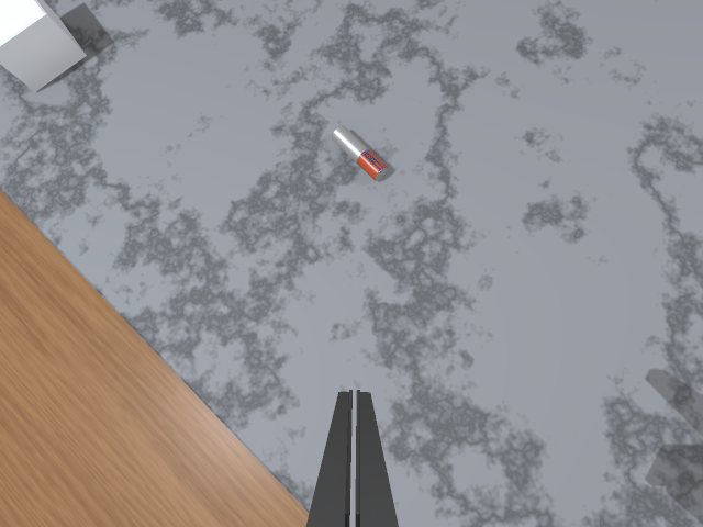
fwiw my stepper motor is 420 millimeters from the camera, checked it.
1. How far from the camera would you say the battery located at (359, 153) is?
That's 388 millimeters.
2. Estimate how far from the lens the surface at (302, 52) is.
The surface at (302, 52) sits about 430 millimeters away.
